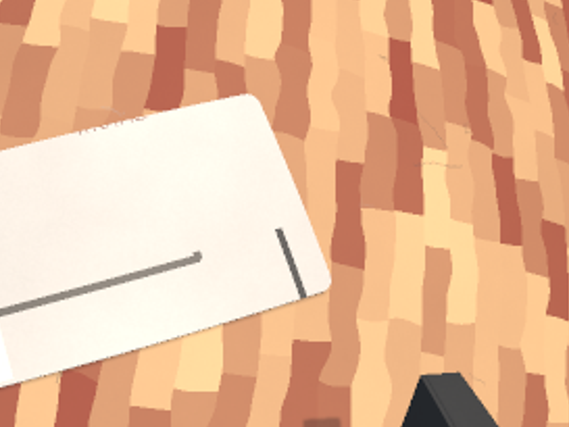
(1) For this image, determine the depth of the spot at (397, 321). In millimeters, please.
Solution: Relative to the camera, the spot at (397, 321) sits at a depth of 167 mm.
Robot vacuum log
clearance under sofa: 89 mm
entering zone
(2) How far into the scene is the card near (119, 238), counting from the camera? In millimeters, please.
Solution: The range from the camera to the card near (119, 238) is 151 mm.
